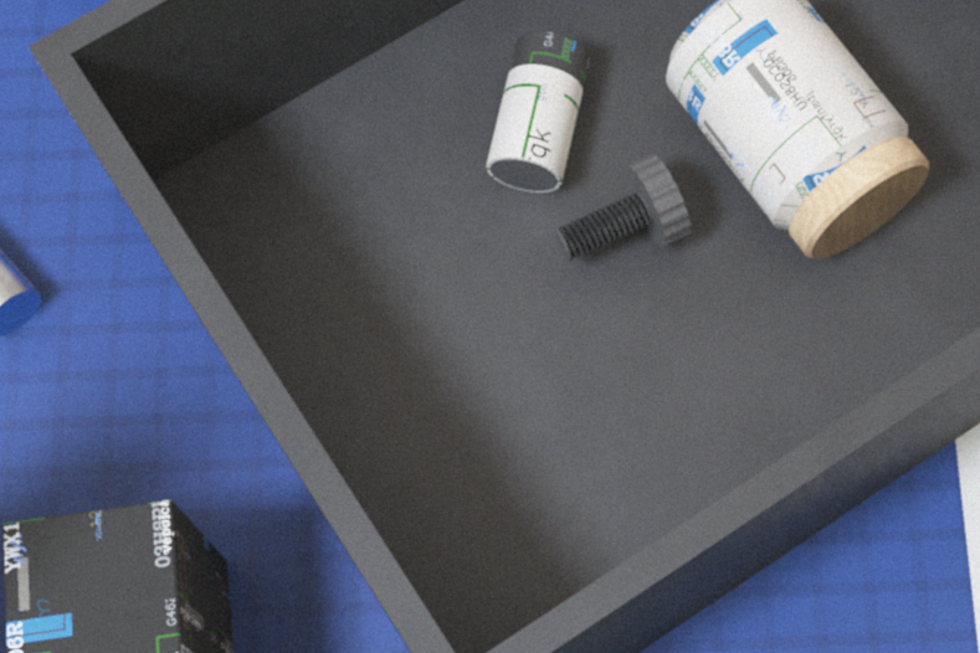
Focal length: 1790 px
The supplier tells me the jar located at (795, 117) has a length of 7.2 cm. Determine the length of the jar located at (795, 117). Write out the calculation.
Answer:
True span ~ 7.2 cm (your figure)
So the length is 7.2 cm.
